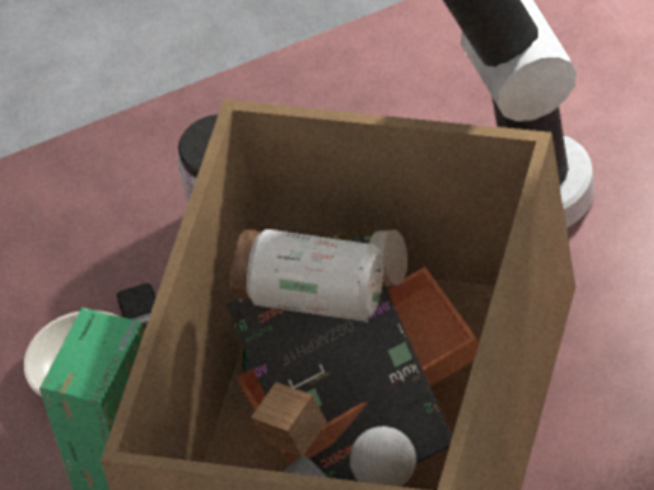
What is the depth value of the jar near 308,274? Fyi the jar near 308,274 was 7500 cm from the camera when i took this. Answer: It looks closer to 376 cm, so I'd double-check that 7500 cm.
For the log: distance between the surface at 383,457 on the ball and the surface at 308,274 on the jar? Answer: My estimate is 17 cm.
